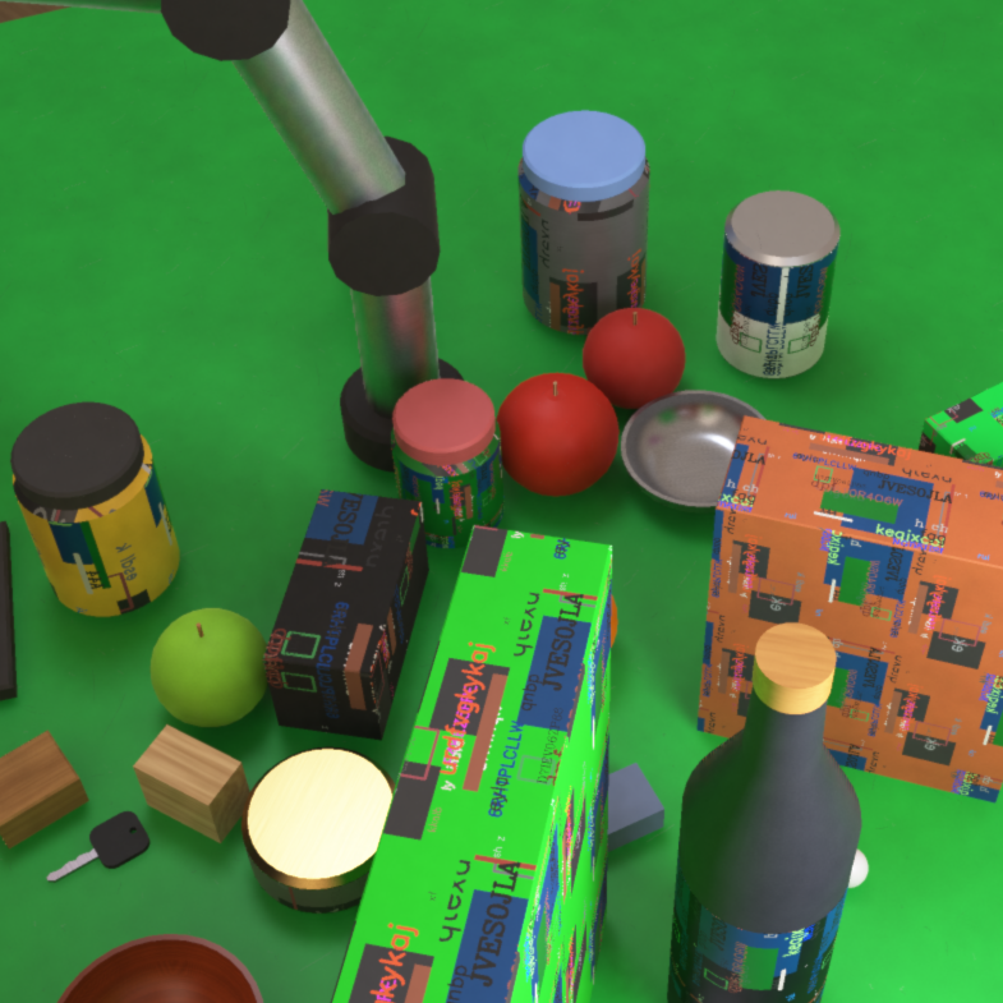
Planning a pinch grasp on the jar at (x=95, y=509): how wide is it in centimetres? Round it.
8 cm.
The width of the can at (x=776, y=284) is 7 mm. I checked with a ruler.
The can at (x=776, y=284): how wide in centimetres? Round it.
Roughly 7 cm. The 7 mm figure must have the wrong number or unit.
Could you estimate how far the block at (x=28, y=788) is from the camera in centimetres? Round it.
92 cm.
